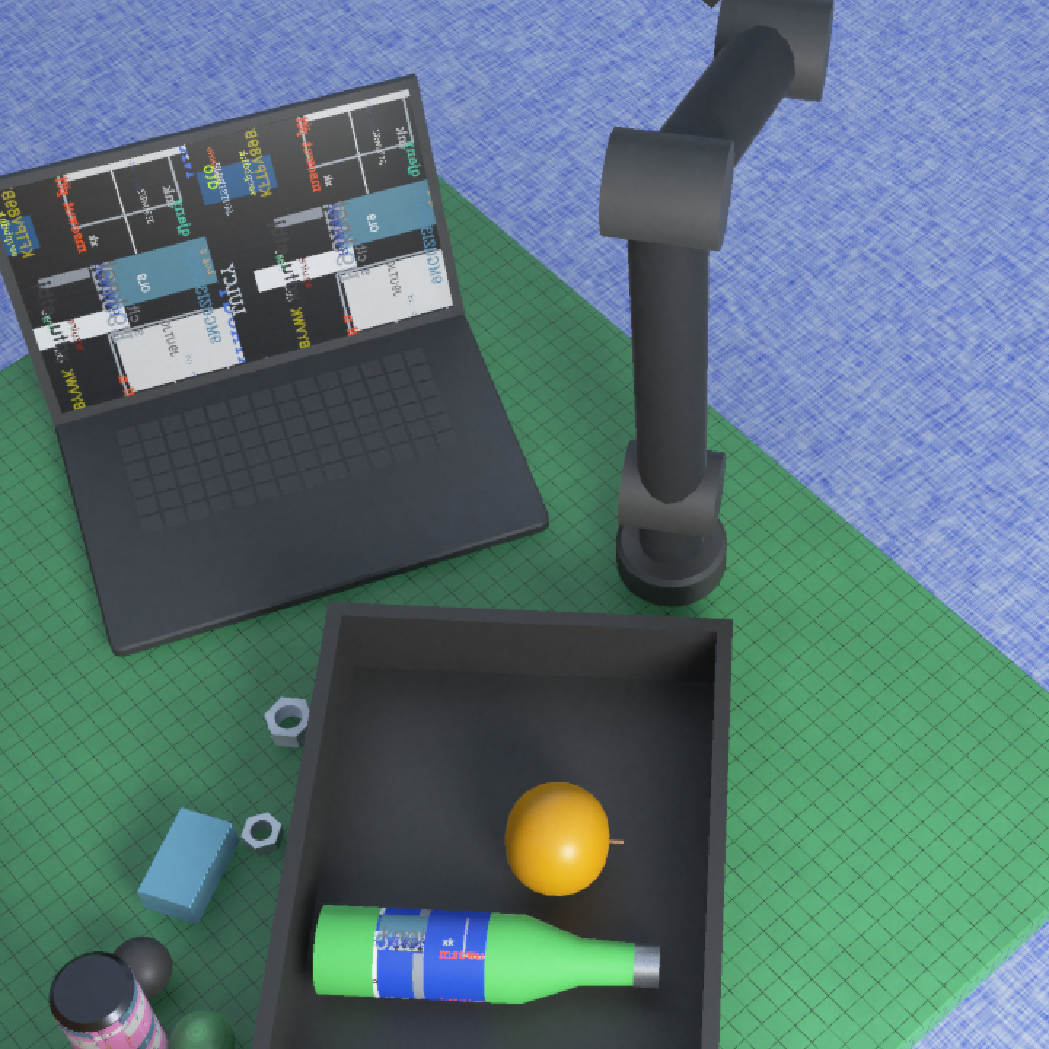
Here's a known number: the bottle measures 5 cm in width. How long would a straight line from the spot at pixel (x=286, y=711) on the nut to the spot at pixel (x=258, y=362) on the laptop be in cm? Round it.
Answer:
29 cm
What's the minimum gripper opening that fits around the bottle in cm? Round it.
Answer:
5 cm
